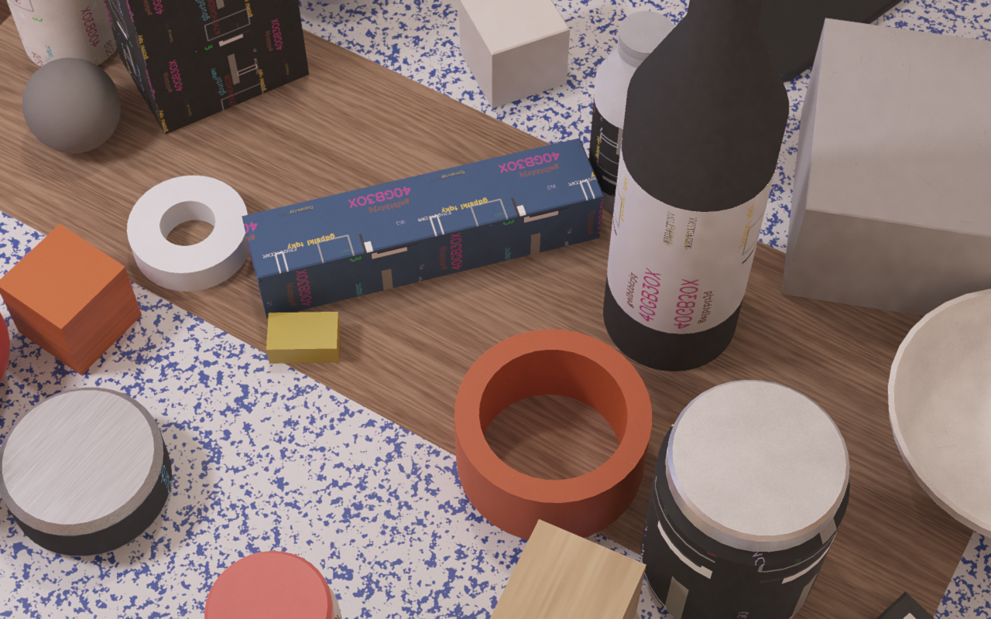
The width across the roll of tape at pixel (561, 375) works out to 4 inches.
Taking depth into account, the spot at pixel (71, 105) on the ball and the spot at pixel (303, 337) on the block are 8 inches apart.
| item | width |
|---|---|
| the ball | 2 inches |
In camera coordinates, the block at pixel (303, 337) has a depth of 31 inches.
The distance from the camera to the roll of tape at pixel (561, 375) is 30 inches.
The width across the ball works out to 2 inches.
